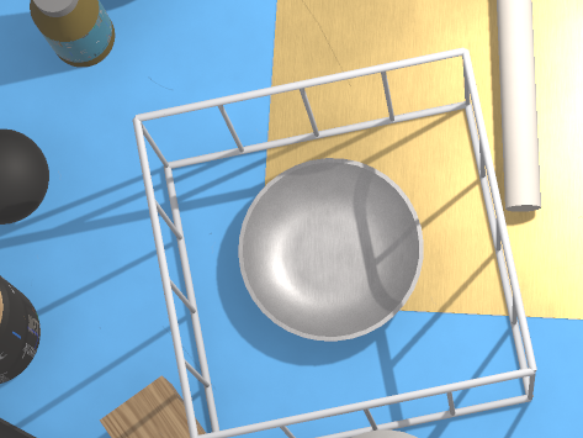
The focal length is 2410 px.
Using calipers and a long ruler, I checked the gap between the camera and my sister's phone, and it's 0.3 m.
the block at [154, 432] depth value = 1.6 m
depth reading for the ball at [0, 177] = 1.6 m
